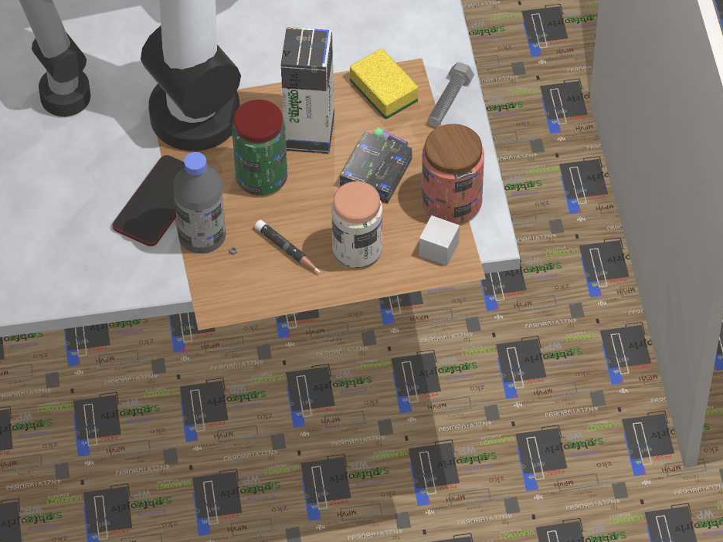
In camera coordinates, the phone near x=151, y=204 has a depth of 3.91 meters.
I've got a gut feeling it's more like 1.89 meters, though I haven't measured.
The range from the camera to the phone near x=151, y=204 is 3.91 meters.
